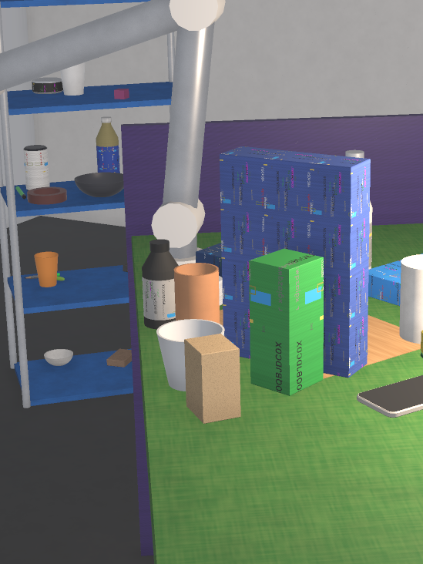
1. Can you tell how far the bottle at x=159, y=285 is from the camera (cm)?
Approx. 185 centimeters.
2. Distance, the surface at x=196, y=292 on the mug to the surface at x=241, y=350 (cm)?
Approx. 11 centimeters.
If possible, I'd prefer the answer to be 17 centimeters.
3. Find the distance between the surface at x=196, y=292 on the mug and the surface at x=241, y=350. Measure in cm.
Approx. 11 centimeters.
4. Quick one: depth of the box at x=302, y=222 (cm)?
Approx. 164 centimeters.
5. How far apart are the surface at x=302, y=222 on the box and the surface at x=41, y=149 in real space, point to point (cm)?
Approx. 189 centimeters.
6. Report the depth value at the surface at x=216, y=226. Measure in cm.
Approx. 241 centimeters.
